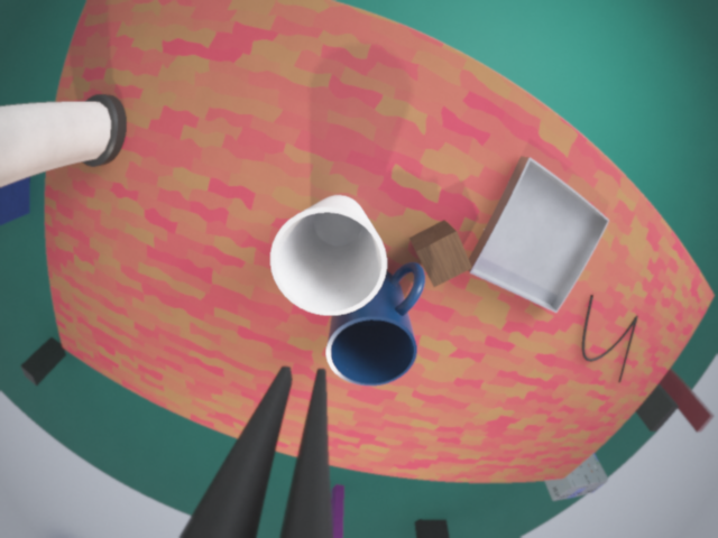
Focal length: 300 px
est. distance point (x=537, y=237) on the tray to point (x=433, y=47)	0.235 m
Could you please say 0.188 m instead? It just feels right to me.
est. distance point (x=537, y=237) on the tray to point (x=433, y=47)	0.235 m
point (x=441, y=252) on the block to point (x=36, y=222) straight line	2.238 m
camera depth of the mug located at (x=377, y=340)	0.325 m
